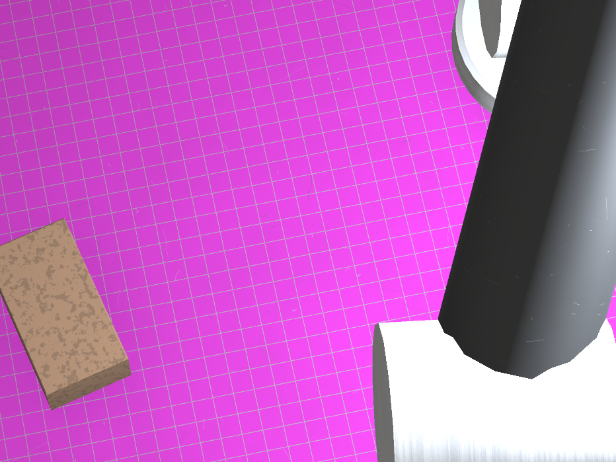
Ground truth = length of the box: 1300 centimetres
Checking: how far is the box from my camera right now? About 129 centimetres.
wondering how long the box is Roughly 11 centimetres. The 1300 centimetres figure must have the wrong number or unit.
